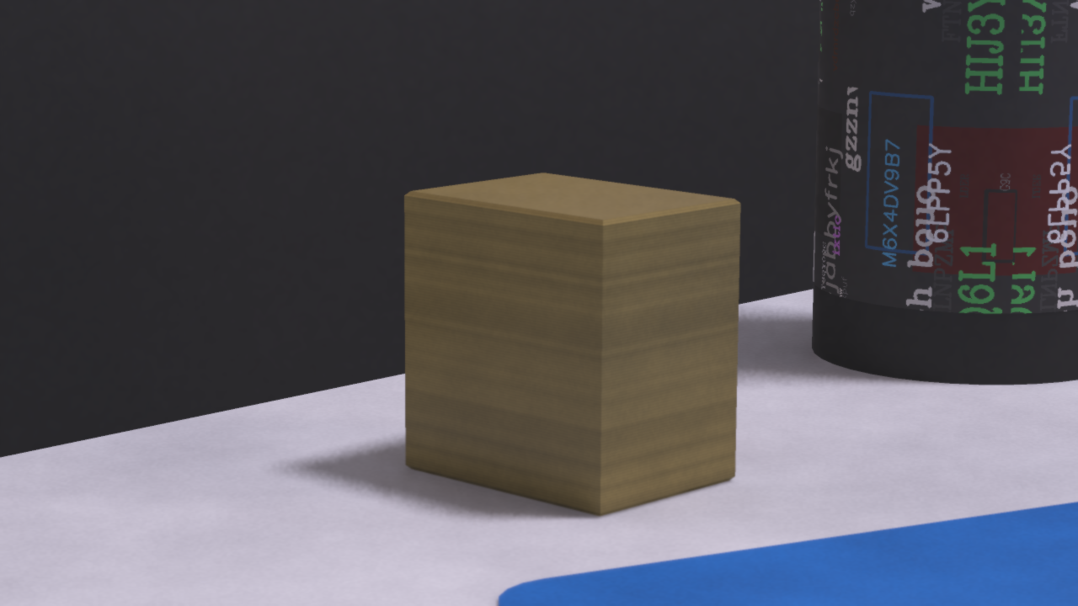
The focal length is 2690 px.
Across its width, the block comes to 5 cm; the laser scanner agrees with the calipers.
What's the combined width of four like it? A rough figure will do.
20 cm.
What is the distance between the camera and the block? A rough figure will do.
About 38 cm.
